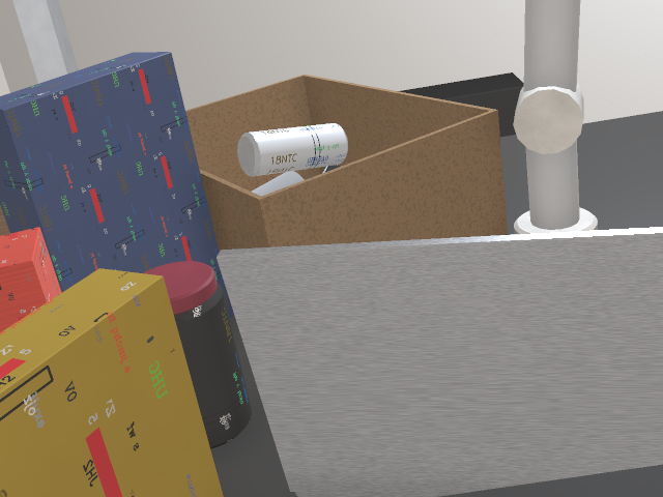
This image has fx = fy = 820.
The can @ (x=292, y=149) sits 39.2 in from the camera.
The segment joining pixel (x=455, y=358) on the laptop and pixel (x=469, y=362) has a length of 0.4 in.
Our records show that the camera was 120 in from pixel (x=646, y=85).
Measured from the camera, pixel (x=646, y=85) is 120 in away.
